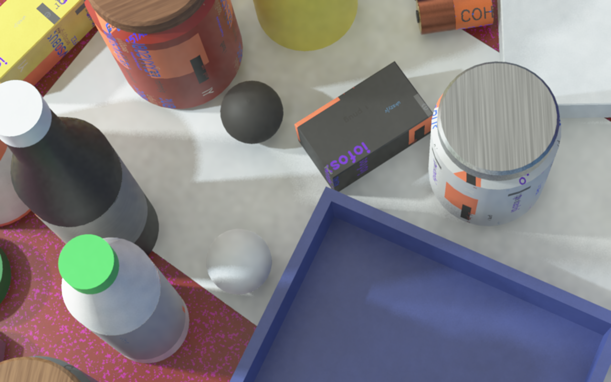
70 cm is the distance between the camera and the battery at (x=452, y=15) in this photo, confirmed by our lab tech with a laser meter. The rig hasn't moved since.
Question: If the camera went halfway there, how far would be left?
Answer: 35 cm

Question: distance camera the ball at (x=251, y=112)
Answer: ~67.5 cm

